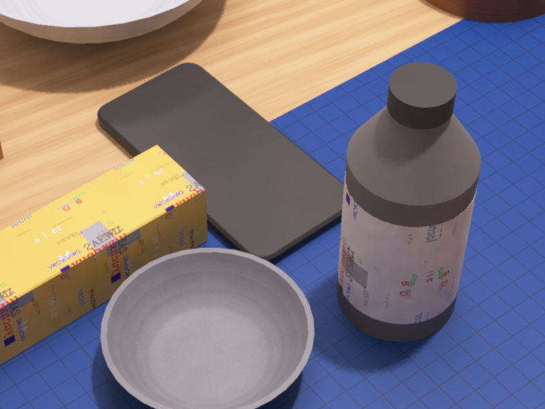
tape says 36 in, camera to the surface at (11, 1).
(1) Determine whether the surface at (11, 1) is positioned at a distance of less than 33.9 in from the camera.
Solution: no
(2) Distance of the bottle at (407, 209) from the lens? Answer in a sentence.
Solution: The bottle at (407, 209) is at a depth of 25.3 in.
